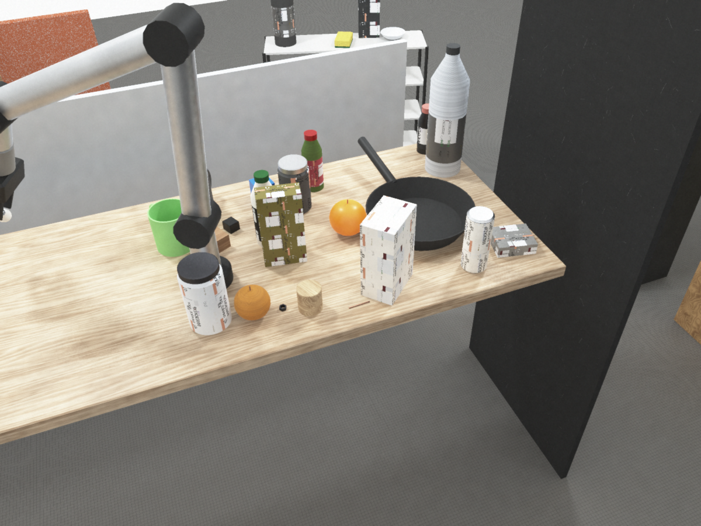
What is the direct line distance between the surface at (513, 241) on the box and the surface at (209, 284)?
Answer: About 62.7 centimetres, straight-line.
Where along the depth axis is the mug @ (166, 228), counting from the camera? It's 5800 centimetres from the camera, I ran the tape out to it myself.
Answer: About 127.3 centimetres, going by the photo. Is 5800 centimetres a typo?
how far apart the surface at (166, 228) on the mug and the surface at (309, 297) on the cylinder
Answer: My estimate is 35.2 centimetres.
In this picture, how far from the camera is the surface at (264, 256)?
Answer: Roughly 127.1 centimetres.
